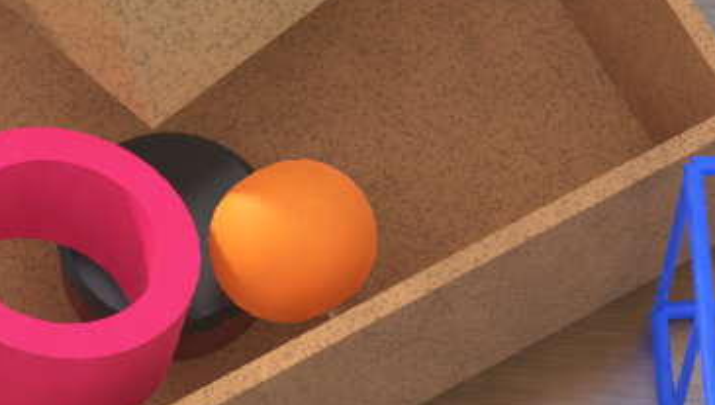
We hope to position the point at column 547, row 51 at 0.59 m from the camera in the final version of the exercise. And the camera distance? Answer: 1.82 m.
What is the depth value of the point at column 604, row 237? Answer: 1.71 m.
